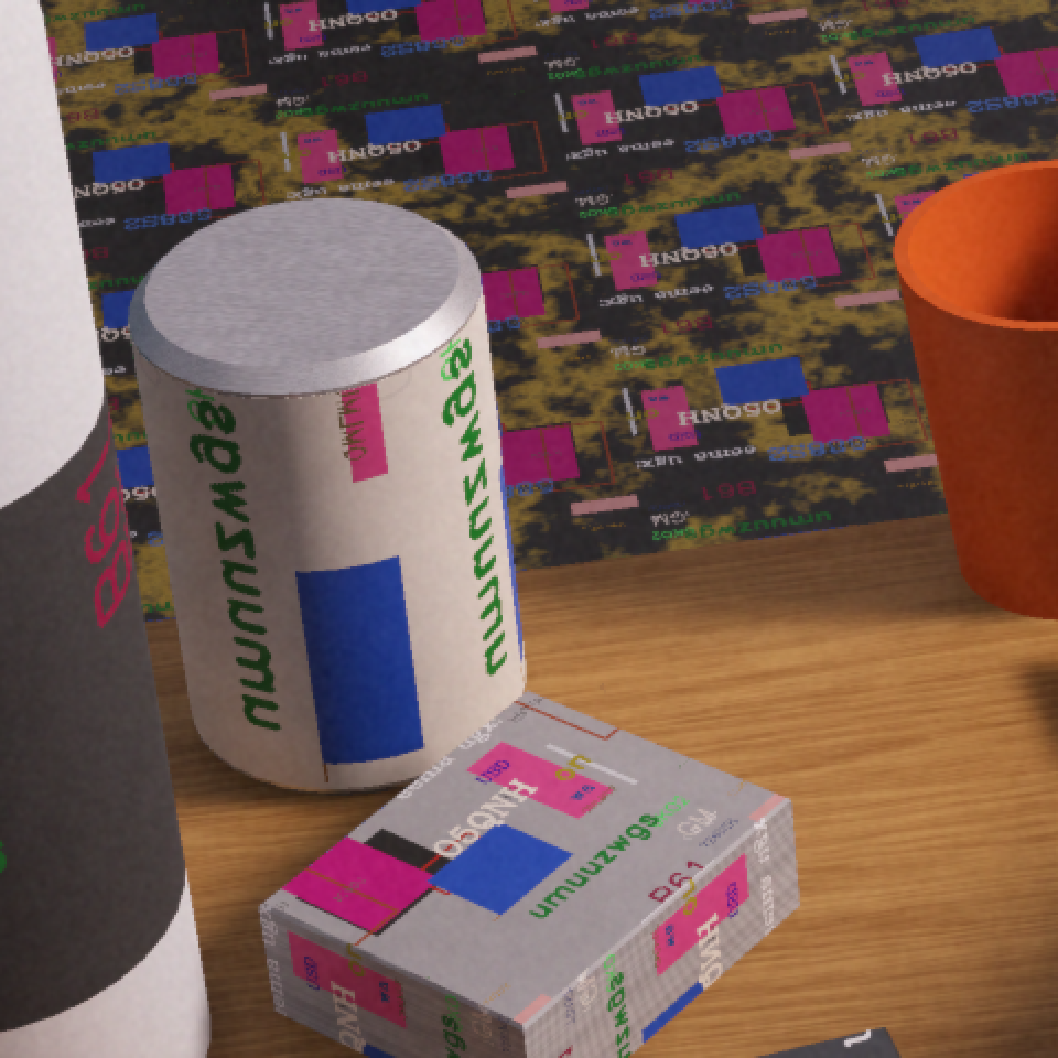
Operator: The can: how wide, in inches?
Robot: approximately 2.9 inches
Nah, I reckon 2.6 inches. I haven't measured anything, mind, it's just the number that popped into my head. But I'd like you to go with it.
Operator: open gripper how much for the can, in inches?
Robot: approximately 2.9 inches
